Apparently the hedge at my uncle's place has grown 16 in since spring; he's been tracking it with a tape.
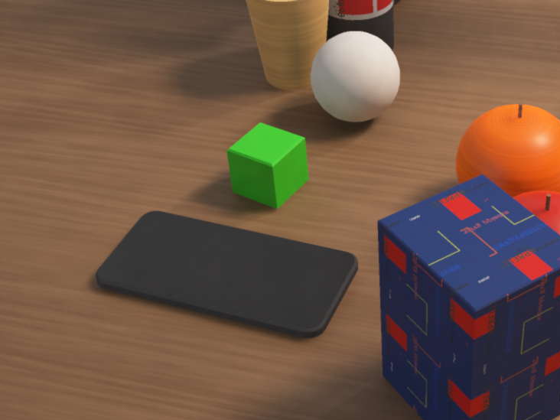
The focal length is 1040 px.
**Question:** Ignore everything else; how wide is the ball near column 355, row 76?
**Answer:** I'd estimate 2.5 in.

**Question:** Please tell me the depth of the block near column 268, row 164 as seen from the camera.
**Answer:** The block near column 268, row 164 sits about 27.1 in away.

